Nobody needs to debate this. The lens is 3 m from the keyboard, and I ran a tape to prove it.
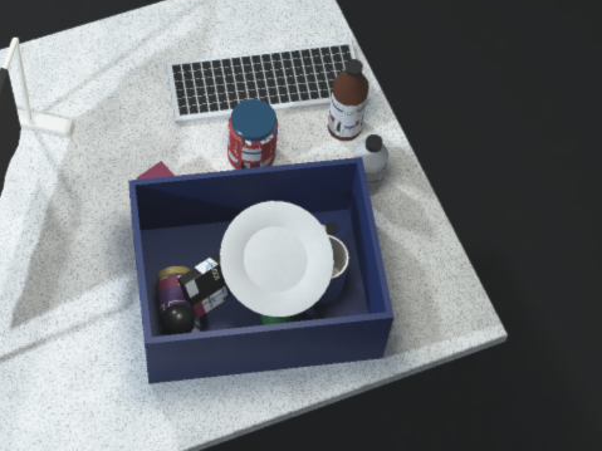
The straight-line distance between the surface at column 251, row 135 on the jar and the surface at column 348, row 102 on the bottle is 0.19 m.
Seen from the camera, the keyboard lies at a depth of 3 m.
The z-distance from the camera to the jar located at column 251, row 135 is 2.79 m.
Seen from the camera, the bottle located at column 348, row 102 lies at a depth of 2.83 m.
